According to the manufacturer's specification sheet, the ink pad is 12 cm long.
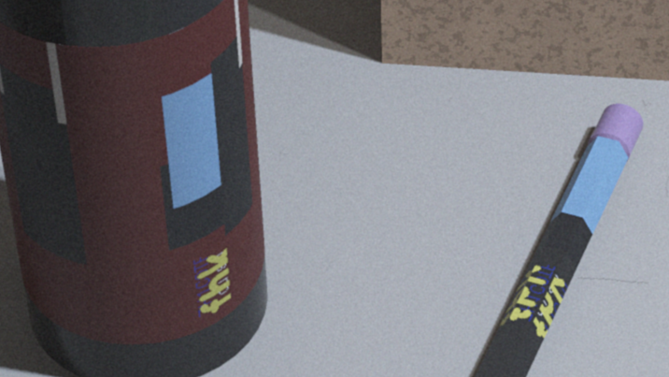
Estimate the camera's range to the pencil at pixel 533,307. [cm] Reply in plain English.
Maybe 54.6 cm.
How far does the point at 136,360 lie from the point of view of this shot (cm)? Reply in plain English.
About 53.9 cm.
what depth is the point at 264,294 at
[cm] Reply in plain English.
Looks like 55.9 cm.
